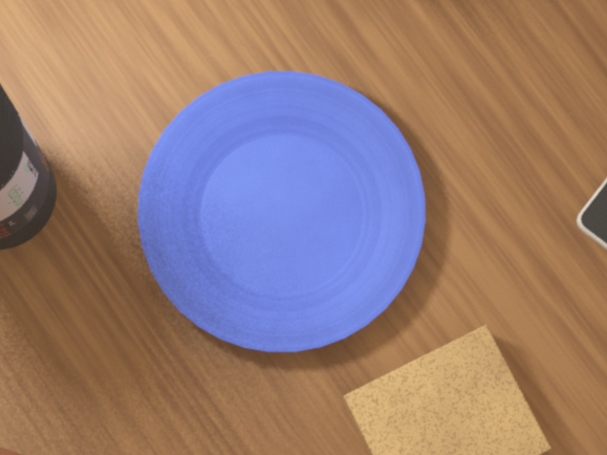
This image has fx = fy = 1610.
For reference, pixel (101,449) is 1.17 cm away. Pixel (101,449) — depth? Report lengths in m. 1.17 cm can't be right. It looks like about 1.17 metres.
